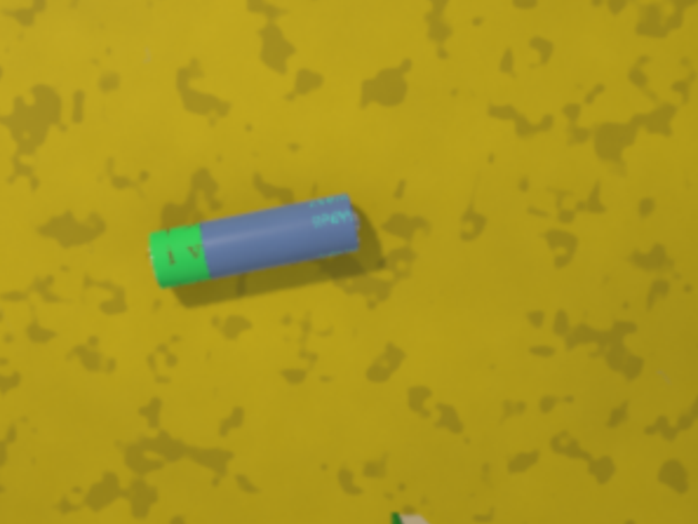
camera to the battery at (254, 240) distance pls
24.3 cm
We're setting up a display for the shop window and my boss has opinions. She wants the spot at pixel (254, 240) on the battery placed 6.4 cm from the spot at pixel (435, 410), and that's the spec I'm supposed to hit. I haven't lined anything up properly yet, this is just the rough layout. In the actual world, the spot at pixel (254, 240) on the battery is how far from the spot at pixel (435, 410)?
6.8 cm
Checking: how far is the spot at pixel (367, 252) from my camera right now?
26 cm
